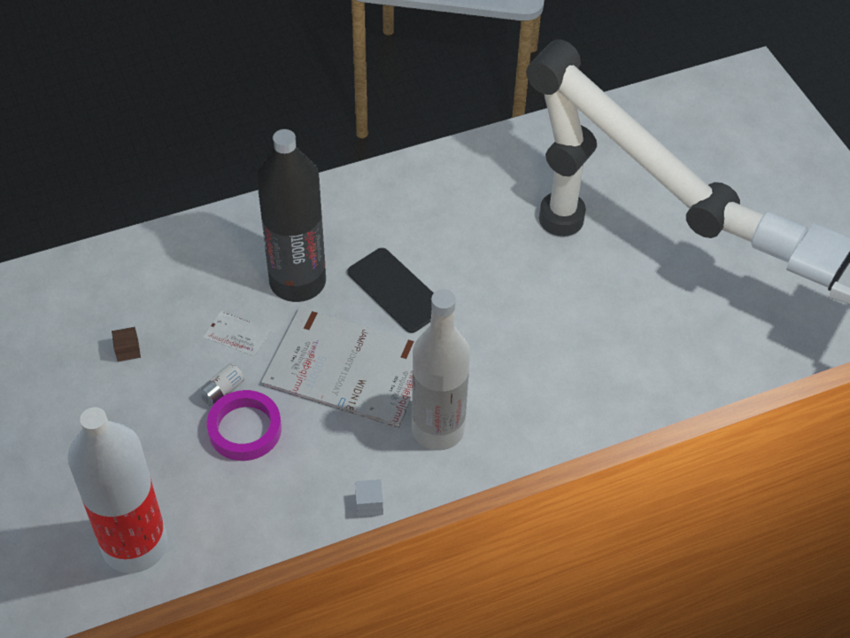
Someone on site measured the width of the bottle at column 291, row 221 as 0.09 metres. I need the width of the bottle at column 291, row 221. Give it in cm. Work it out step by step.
Real span = 9.0 cm (your figure)
So the width is 9.0 cm.
